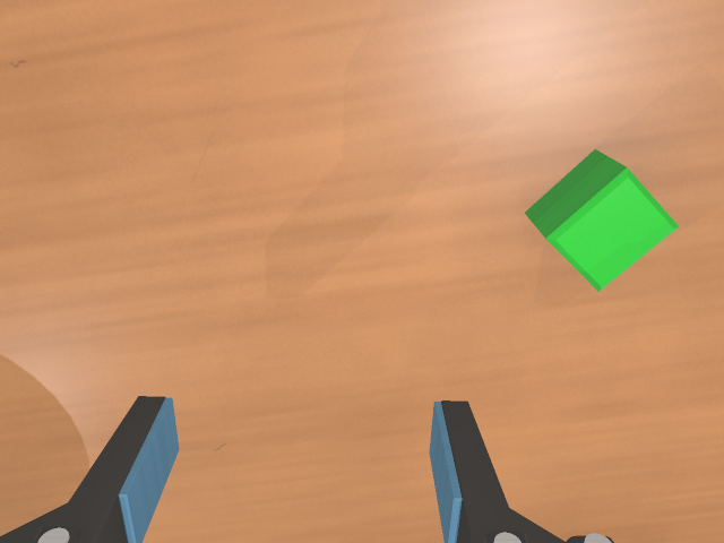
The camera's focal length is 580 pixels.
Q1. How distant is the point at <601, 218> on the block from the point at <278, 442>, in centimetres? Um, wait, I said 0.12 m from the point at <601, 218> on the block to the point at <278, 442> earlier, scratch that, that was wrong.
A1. roughly 11.2 cm

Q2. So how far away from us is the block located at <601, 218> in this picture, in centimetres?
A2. roughly 12.5 cm

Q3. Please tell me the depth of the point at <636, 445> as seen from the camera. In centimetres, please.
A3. roughly 17.6 cm

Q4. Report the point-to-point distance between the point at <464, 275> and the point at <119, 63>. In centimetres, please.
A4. roughly 9.8 cm

